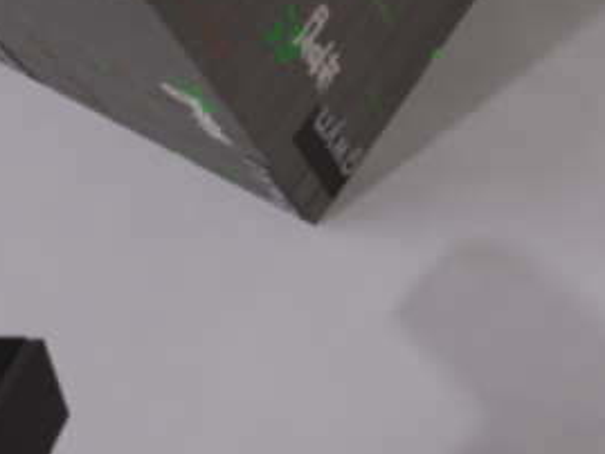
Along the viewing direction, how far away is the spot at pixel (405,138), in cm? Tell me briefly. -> 15.2 cm.
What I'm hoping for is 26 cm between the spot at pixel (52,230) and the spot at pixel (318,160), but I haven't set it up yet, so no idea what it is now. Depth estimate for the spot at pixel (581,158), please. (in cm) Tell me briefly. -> Somewhere near 13.8 cm.
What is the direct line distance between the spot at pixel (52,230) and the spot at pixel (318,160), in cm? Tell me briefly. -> 5.5 cm or so.
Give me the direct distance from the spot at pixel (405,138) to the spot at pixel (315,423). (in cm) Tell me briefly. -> Roughly 5.1 cm.
